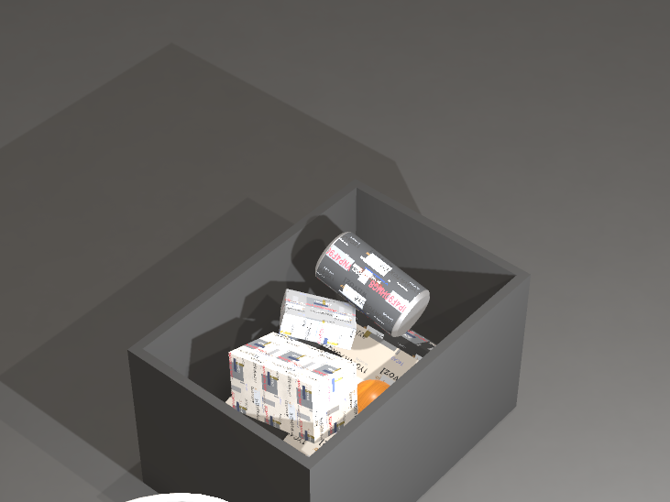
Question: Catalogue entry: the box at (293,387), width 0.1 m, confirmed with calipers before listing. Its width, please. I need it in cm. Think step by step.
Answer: Real size ≈ 10.0 cm (as stated)
There's nothing to calculate: the width is 10.0 cm.
